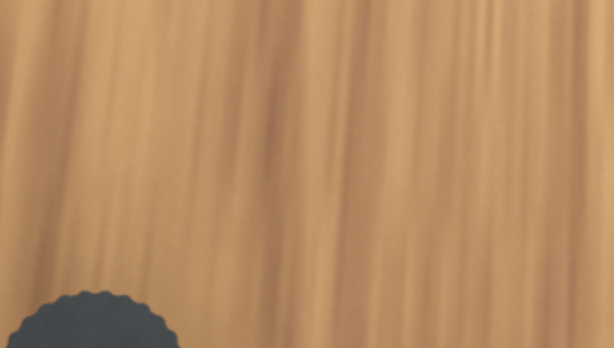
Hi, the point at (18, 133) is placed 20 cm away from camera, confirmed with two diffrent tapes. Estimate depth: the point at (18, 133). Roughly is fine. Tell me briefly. Measured from the camera, the point at (18, 133) is 20 cm away.
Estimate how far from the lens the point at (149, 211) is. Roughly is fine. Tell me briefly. The camera is separated from the point at (149, 211) by 20 cm.
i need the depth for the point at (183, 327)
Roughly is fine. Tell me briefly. The point at (183, 327) is at a depth of 20 cm.
